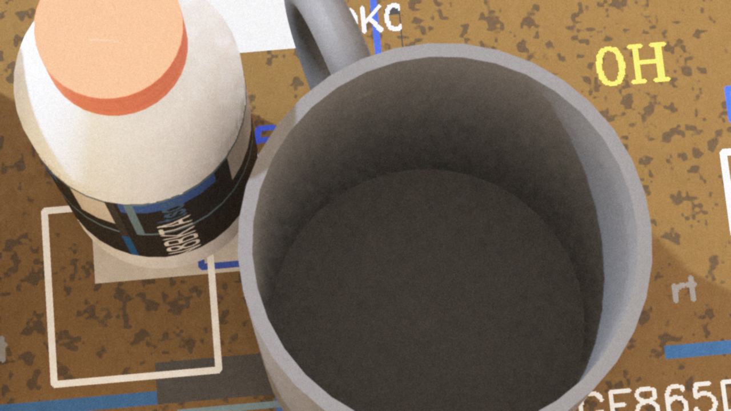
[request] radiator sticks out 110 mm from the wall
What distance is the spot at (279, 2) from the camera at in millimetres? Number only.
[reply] 539
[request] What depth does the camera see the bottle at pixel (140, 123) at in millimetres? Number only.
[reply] 423
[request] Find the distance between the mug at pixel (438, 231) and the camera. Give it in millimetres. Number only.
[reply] 521
